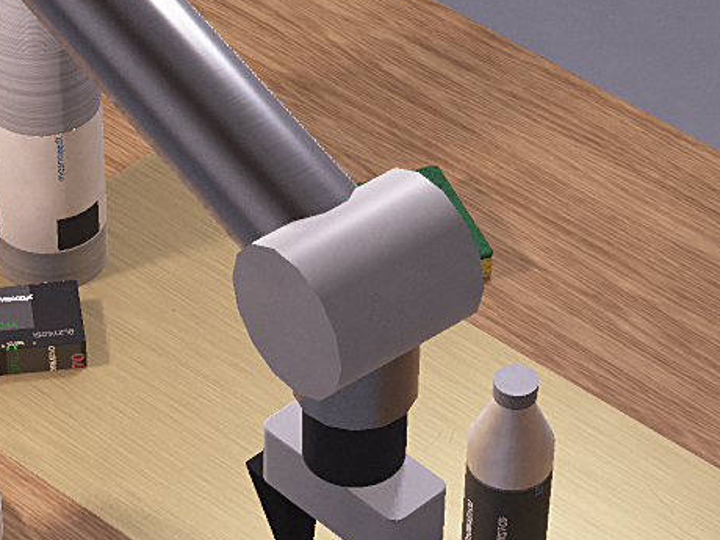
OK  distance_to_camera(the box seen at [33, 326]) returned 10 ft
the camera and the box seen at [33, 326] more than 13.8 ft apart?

No.

